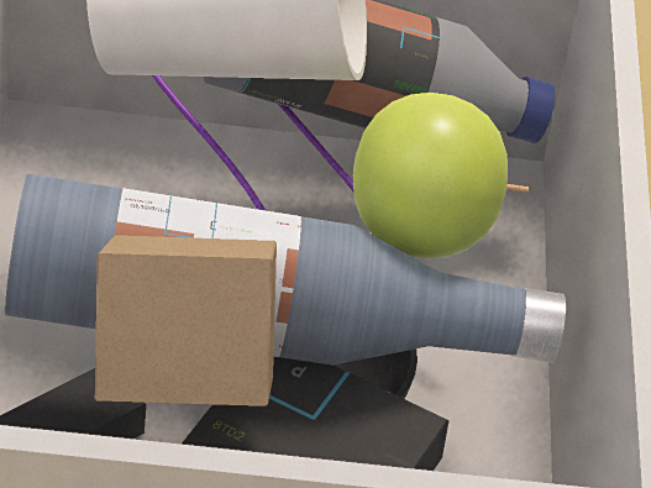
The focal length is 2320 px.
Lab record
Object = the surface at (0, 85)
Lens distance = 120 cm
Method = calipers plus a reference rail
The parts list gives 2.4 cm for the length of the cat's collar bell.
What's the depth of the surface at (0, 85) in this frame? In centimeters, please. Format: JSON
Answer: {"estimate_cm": 120}
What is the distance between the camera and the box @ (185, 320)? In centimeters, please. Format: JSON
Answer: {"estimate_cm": 92}
